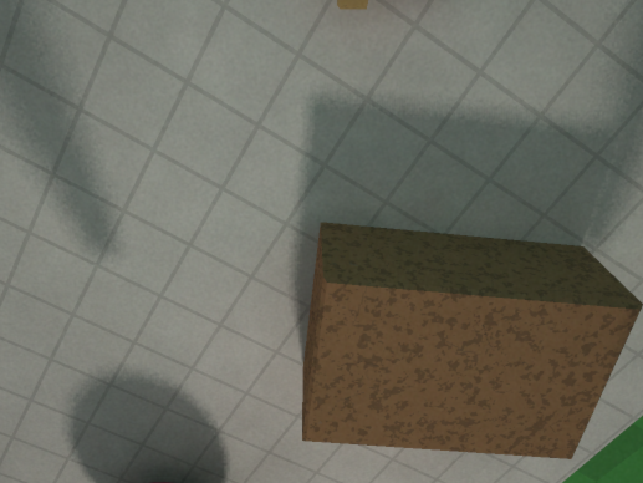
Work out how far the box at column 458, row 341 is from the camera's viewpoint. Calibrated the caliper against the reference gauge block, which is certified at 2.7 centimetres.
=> 10.6 centimetres, roughly.
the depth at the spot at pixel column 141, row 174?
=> Looks like 11.7 centimetres.
